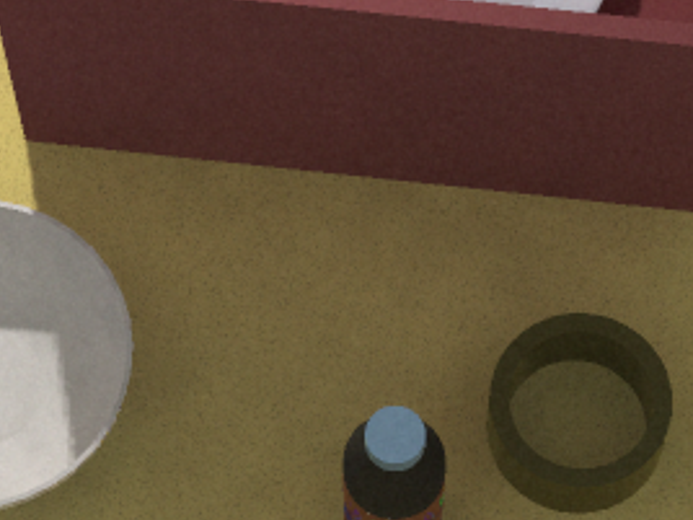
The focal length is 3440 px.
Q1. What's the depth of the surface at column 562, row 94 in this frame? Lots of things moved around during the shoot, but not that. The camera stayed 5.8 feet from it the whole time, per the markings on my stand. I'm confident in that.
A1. According to the information above, 5.8 feet.

